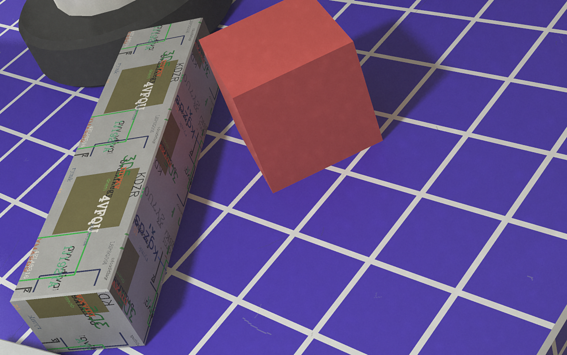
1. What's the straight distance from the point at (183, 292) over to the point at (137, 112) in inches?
I'd say 4 inches.
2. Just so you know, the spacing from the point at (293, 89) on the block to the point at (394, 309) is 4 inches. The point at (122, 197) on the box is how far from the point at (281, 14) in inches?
4 inches
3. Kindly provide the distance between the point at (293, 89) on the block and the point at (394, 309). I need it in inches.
Straight line: 4 inches.
